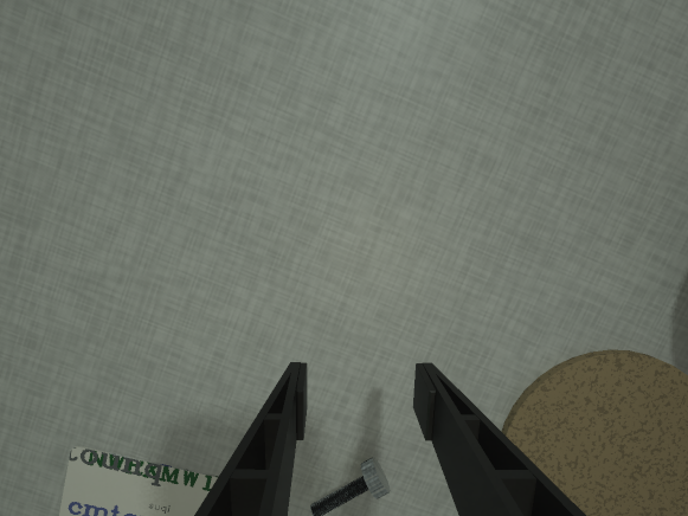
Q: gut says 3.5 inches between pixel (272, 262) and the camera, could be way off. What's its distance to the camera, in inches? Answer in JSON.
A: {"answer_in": 5.8}
